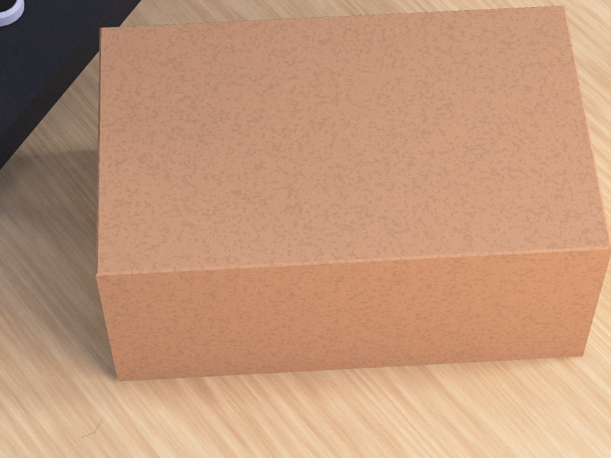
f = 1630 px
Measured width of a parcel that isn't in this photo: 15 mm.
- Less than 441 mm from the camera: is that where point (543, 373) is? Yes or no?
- no
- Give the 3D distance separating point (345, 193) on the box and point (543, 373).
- roughly 115 mm
